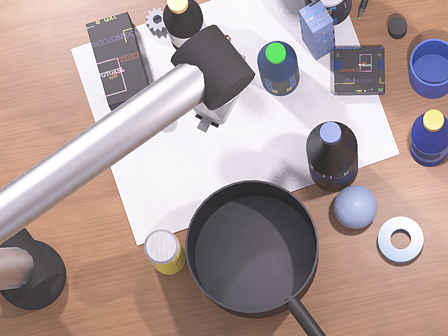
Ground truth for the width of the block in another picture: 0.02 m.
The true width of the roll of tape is 0.07 m.
